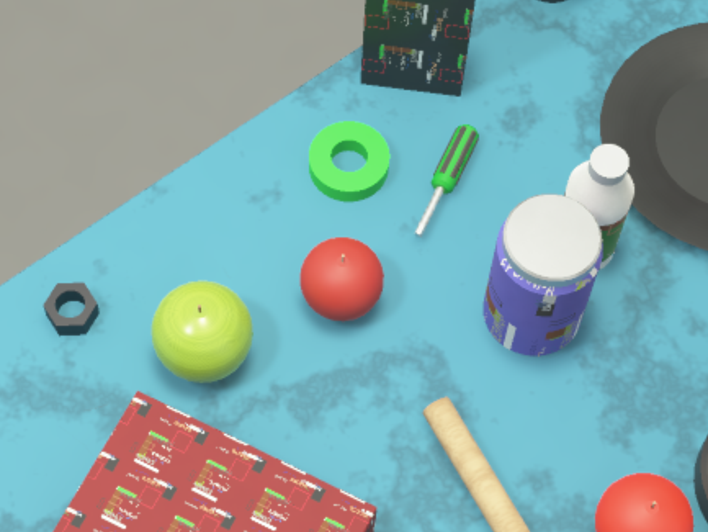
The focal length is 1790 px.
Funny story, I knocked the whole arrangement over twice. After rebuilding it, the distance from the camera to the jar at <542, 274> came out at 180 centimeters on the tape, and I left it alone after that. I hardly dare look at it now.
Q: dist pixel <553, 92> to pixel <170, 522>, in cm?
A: 71cm.
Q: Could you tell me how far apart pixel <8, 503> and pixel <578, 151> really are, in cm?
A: 76cm.
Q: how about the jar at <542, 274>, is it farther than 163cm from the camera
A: Yes.
